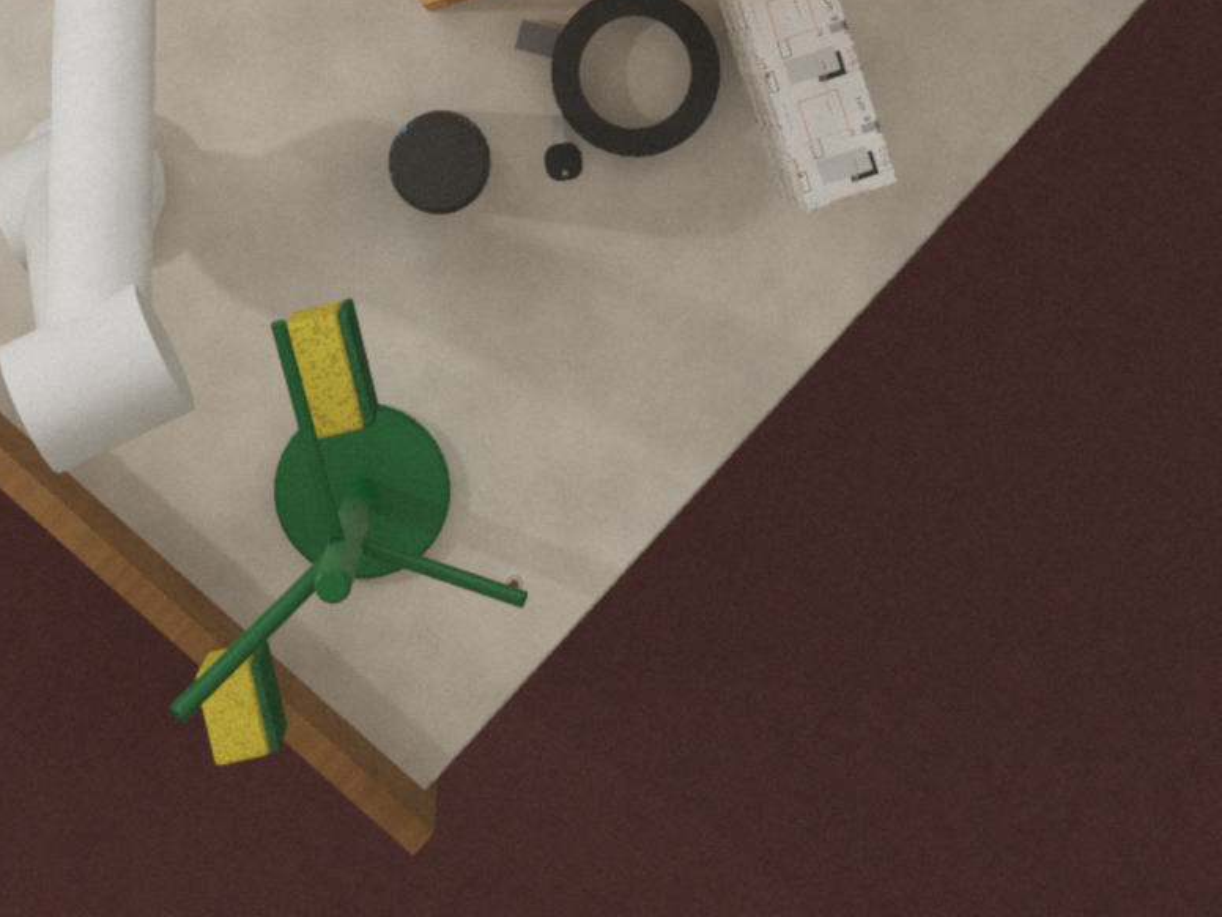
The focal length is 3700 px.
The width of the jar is 7 centimeters.
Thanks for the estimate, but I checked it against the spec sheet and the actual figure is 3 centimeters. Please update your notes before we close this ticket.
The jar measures 3 centimeters across.
